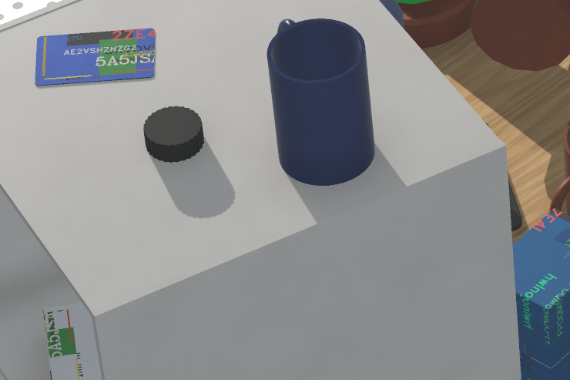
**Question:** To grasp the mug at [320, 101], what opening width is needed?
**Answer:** 7 cm

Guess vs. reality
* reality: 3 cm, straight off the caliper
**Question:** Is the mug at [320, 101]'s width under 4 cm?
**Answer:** yes

